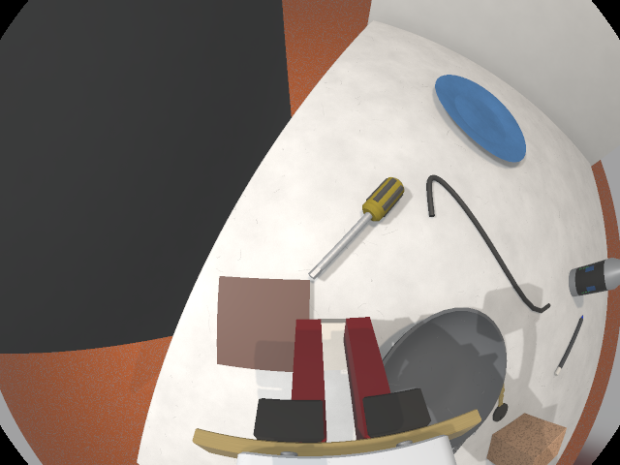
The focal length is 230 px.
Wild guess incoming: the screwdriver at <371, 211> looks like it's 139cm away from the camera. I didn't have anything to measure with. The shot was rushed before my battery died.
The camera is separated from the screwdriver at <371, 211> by 19.8cm.
